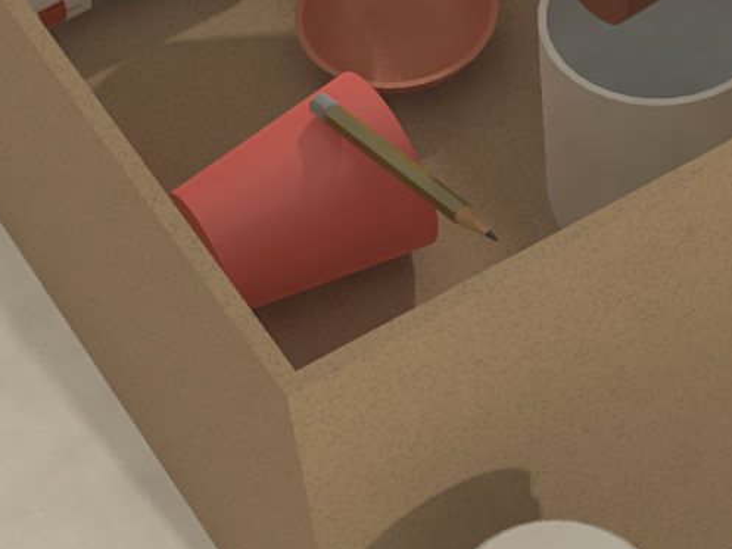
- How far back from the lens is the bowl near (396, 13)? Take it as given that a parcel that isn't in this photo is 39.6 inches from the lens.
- 43.1 inches
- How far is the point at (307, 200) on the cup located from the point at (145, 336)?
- 4.4 inches
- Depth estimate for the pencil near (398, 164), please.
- 36.9 inches
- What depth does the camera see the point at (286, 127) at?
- 38.6 inches
